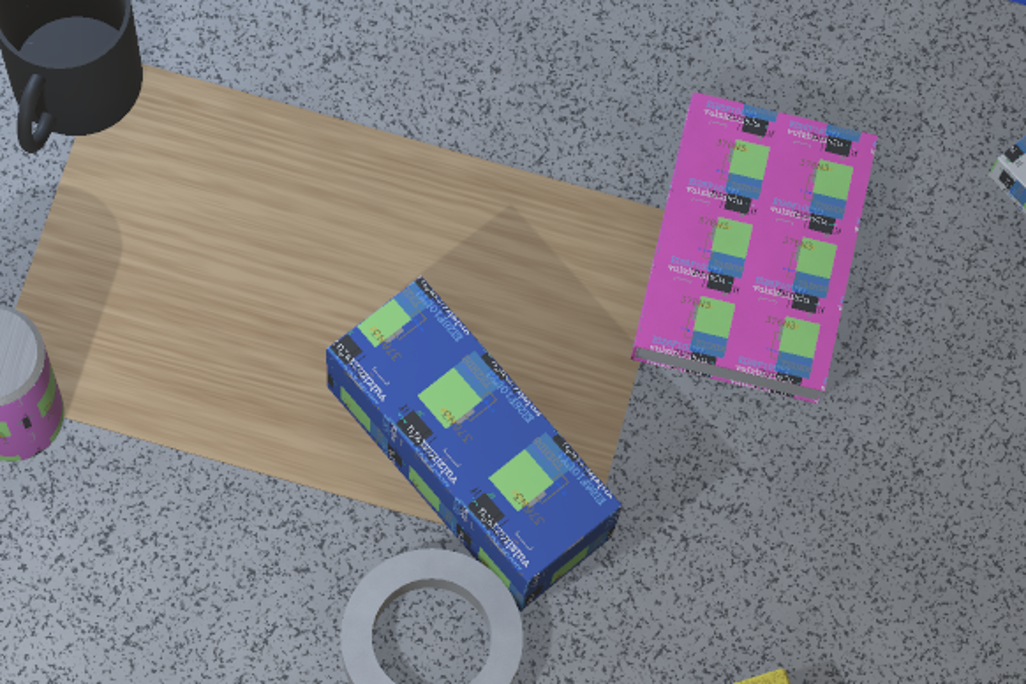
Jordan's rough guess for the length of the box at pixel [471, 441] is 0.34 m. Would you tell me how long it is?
approx. 0.21 m
